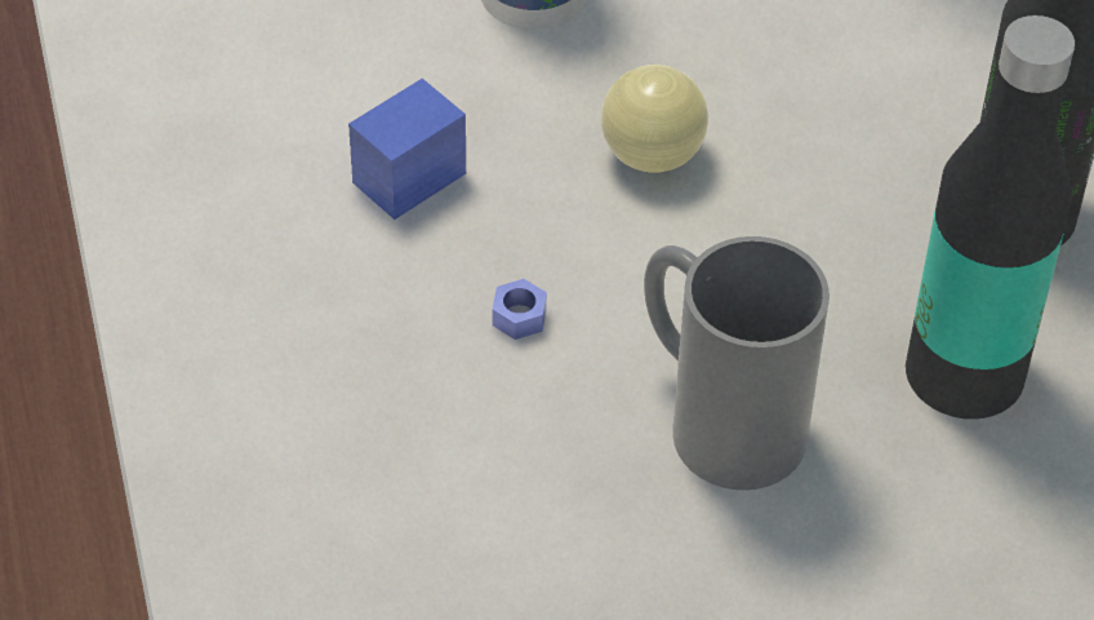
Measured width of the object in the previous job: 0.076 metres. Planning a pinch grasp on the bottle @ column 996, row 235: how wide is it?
0.059 metres

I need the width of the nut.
0.027 metres

